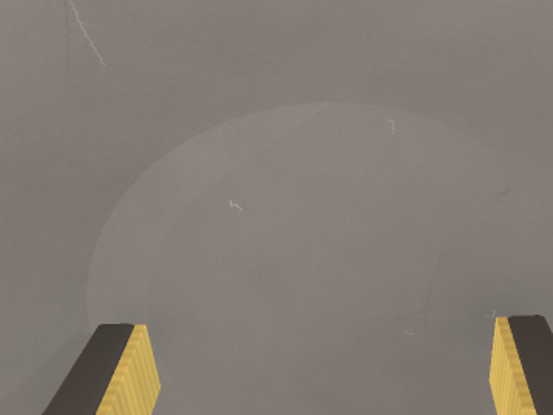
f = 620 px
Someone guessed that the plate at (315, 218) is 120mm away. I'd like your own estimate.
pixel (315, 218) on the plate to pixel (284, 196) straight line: 8mm.
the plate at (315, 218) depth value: 137mm.
